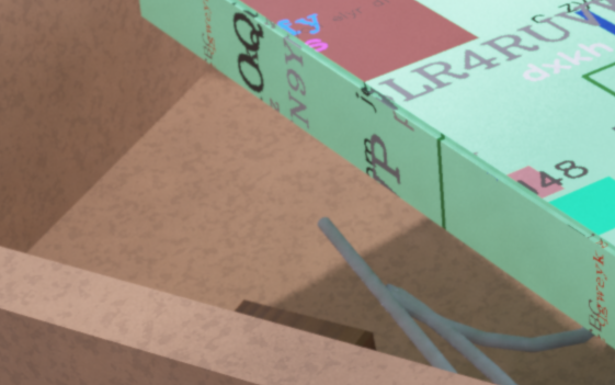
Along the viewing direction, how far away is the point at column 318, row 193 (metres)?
About 0.626 metres.

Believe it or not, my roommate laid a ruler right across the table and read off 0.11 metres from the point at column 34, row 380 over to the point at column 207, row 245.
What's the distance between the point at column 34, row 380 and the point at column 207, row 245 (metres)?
0.11 metres

